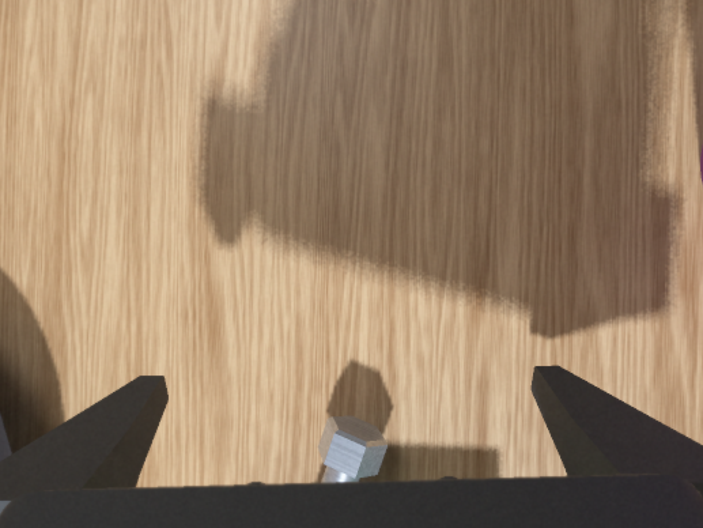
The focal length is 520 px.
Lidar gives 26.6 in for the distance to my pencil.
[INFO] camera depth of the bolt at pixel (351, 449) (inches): 6.3
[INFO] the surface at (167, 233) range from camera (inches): 7.9
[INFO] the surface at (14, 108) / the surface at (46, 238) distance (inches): 2.3
